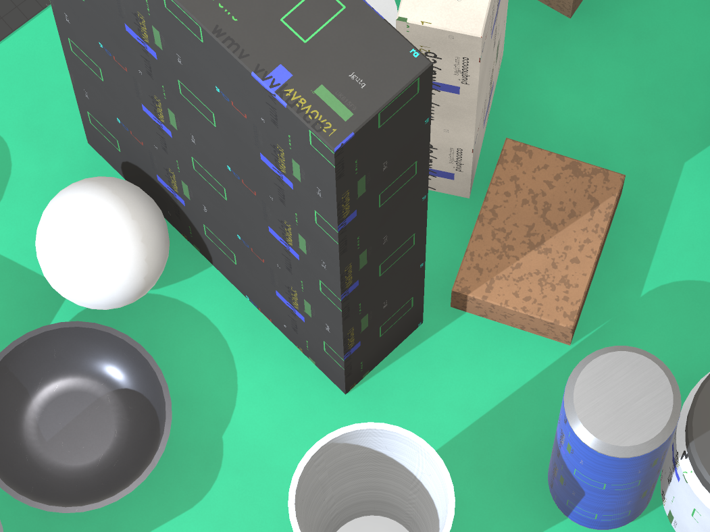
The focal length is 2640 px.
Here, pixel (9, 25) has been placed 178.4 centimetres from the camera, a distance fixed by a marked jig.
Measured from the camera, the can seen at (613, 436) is 95.5 centimetres away.
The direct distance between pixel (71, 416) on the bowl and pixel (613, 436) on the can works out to 23.8 centimetres.
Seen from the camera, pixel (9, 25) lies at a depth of 178.4 centimetres.
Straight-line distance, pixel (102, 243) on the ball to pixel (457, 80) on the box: 15.8 centimetres.
